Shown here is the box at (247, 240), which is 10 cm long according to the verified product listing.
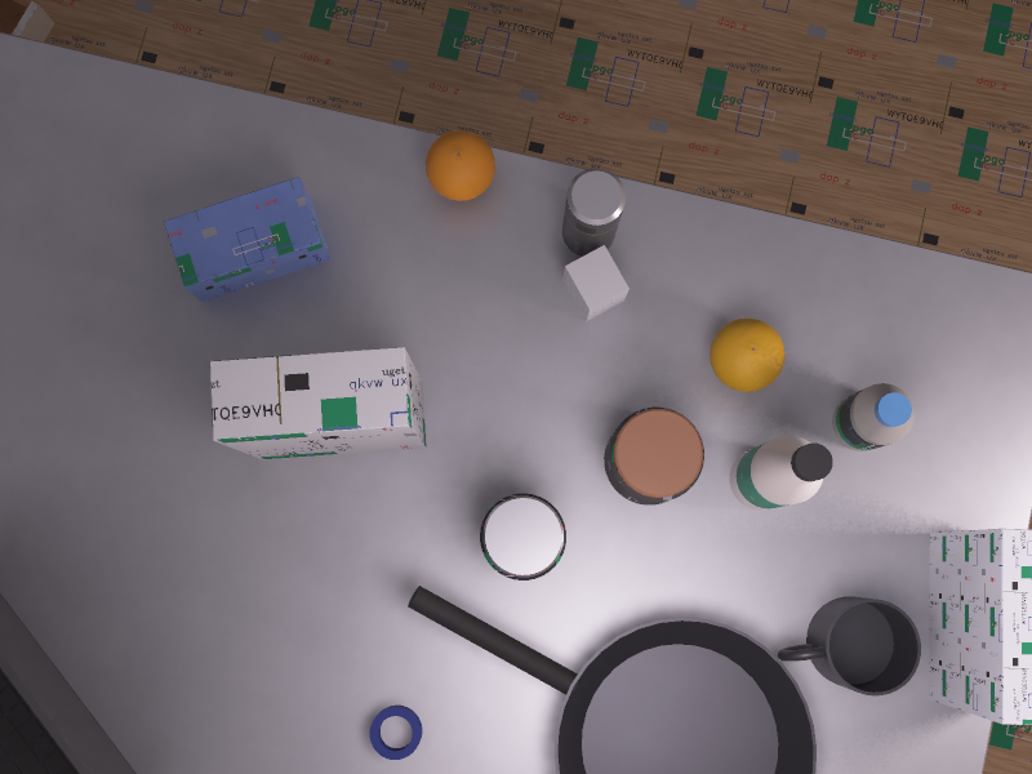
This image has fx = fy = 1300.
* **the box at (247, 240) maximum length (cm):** 10
